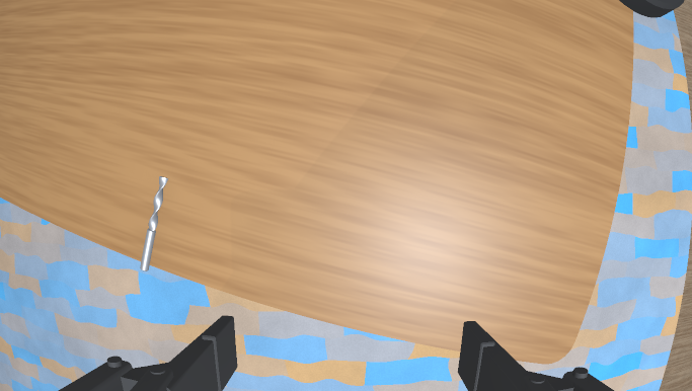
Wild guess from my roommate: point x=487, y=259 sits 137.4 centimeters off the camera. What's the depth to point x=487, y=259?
~18.5 centimeters
